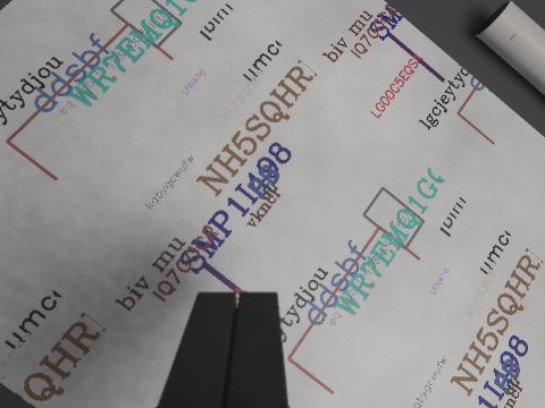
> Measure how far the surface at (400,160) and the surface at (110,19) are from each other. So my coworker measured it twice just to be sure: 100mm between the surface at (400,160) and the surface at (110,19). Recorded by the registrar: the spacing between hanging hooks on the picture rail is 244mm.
100mm.
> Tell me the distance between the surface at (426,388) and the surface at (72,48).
~147mm.
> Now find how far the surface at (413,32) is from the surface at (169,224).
~106mm.
